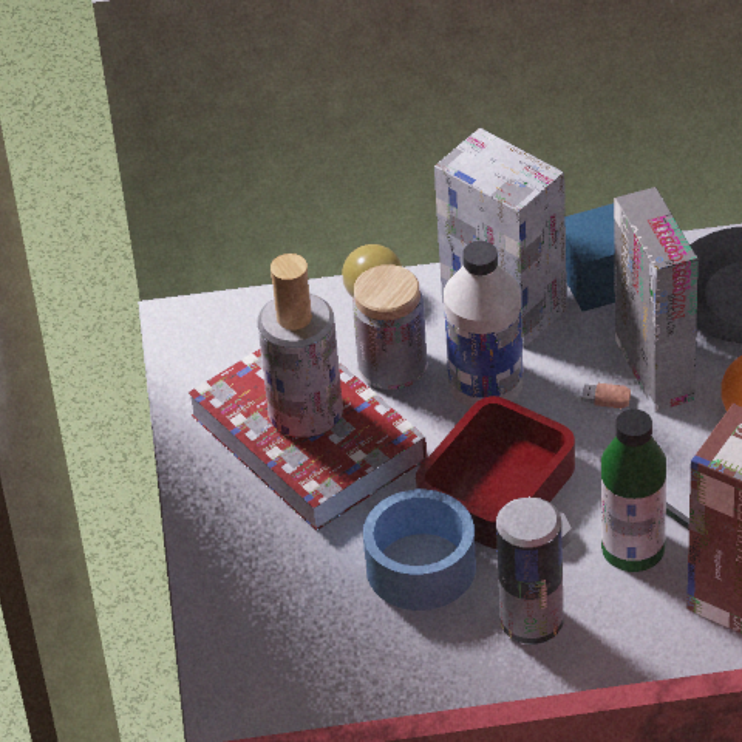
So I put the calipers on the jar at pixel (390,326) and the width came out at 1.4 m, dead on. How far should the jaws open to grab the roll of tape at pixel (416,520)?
About 0.09 m.
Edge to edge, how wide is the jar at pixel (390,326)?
That 1.4 m doesn't fit this picture. I'd estimate 0.06 m.
